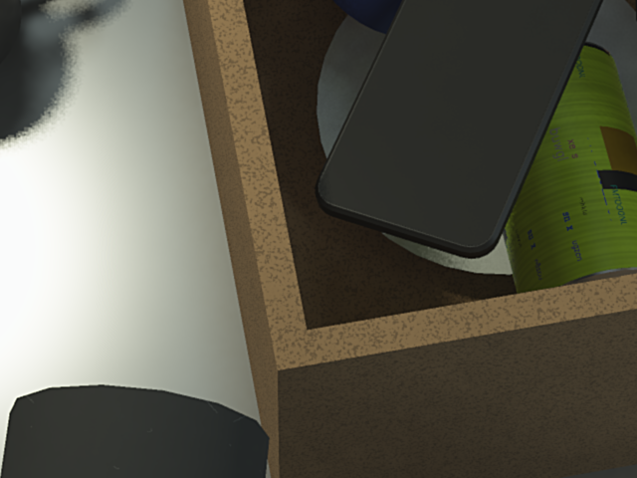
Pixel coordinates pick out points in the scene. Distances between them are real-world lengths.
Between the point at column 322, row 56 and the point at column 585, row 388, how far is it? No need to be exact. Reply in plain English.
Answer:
I get 26 centimetres.
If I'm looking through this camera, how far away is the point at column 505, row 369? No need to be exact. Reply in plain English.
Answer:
Maybe 88 centimetres.
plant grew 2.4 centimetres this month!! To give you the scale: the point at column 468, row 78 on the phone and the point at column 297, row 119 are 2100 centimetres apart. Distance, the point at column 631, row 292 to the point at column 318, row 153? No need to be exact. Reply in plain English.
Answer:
About 28 centimetres.
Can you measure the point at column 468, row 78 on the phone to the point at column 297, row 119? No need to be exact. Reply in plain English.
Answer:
About 19 centimetres, going by the photo. Is 2100 centimetres a typo?
